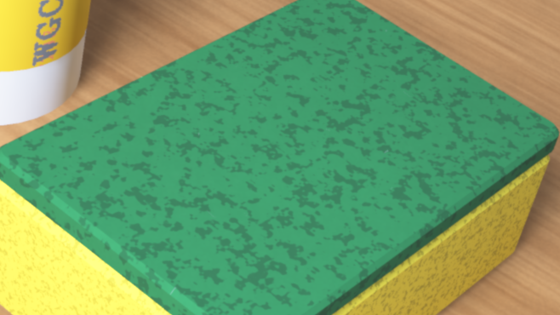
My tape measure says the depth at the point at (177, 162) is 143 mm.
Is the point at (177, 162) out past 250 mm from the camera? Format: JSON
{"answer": false}

